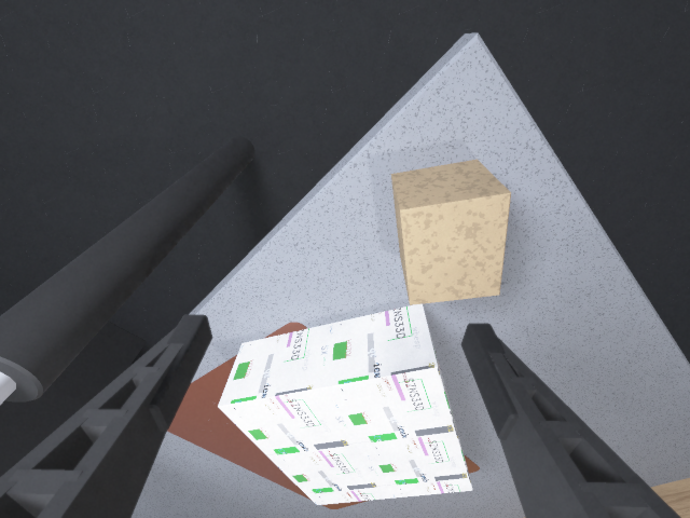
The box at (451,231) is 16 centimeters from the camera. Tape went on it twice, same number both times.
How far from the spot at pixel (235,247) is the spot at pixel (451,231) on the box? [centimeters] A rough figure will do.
111 centimeters
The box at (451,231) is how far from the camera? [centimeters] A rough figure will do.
16 centimeters
